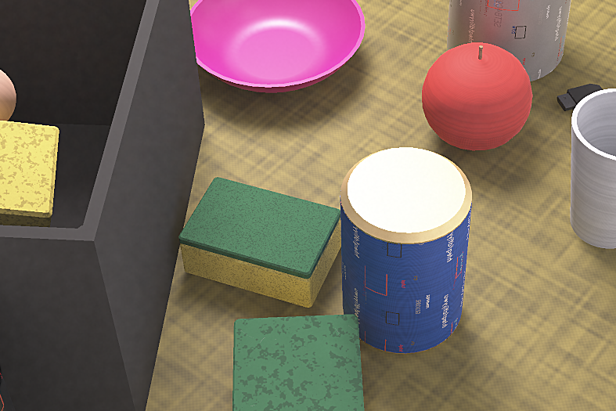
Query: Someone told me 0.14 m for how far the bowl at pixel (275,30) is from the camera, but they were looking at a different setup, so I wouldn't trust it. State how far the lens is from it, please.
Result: 0.958 m
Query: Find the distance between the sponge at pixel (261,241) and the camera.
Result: 0.77 m
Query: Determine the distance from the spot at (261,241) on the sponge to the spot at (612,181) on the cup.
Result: 0.217 m
